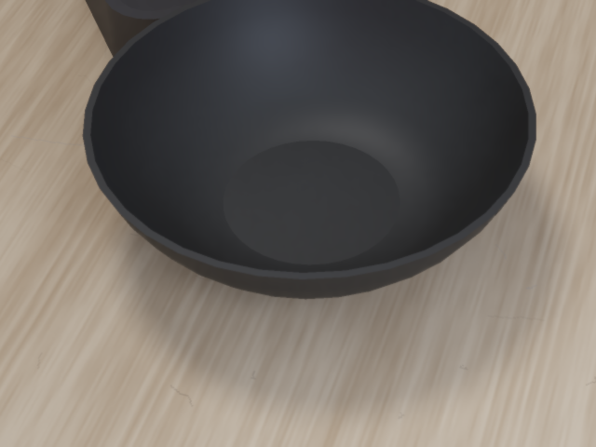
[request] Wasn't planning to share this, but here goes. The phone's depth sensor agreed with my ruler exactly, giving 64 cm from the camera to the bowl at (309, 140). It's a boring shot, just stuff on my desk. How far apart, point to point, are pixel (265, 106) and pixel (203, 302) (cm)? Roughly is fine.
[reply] 12
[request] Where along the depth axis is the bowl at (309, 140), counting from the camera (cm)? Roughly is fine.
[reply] 64
